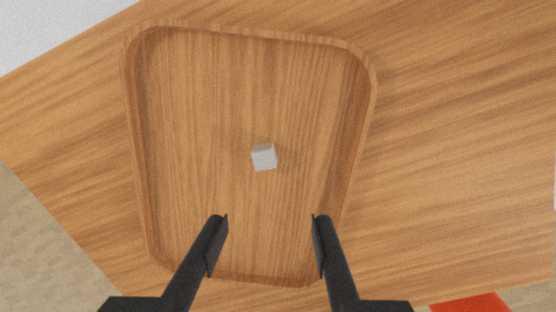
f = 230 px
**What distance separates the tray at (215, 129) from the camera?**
around 22.5 cm

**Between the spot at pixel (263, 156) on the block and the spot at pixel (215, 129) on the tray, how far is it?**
around 5.6 cm

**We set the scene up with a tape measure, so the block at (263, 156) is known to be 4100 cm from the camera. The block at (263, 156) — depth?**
It looks closer to 21.1 cm, so I'd double-check that 4100 cm.

